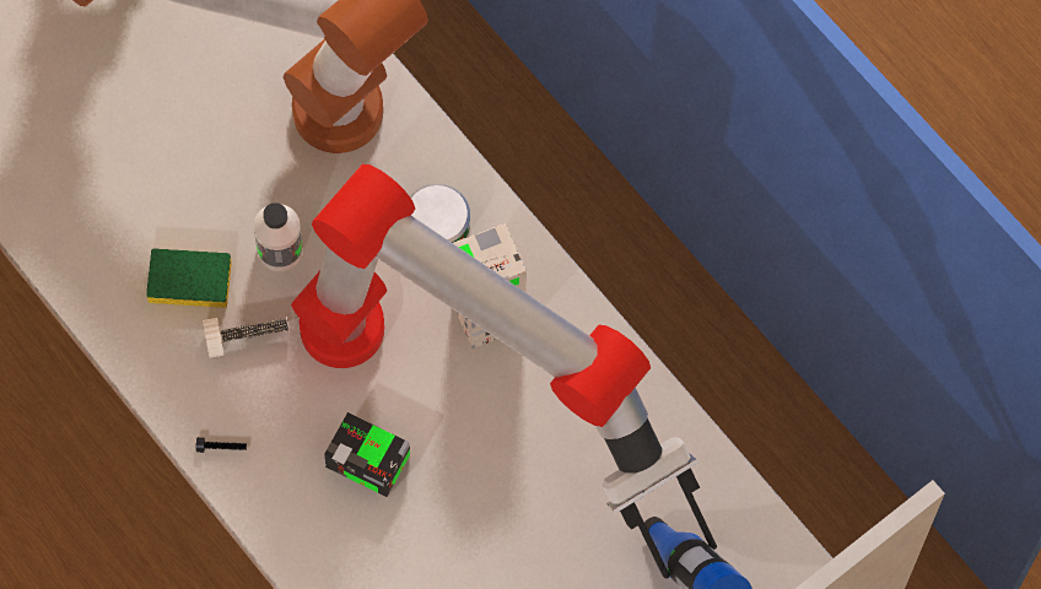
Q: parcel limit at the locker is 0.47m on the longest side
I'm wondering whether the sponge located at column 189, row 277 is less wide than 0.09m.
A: Yes
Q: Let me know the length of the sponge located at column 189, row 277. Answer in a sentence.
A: It's about 0.1m long.
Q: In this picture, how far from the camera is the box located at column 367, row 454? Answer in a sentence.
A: It's 4.16m away.
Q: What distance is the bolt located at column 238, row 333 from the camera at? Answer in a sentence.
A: It's about 4.24m away.
